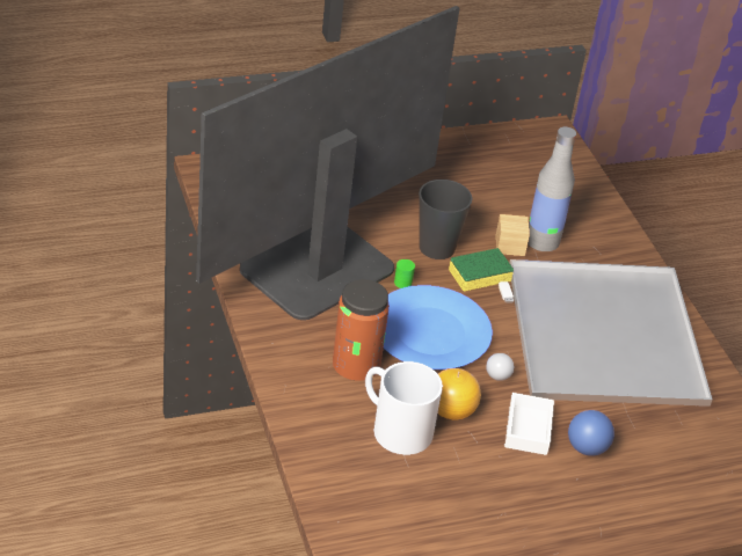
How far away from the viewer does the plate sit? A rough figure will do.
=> 245 cm
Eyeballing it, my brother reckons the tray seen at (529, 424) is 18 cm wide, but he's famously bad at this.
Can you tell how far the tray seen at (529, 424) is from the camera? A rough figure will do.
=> 231 cm
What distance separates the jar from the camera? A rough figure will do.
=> 227 cm
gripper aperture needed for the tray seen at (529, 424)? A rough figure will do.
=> 6 cm
